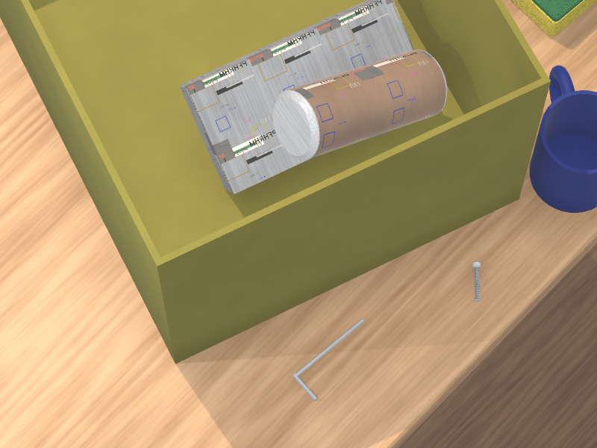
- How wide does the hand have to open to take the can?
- ~0.05 meters
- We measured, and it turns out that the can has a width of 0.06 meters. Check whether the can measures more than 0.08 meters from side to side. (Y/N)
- N
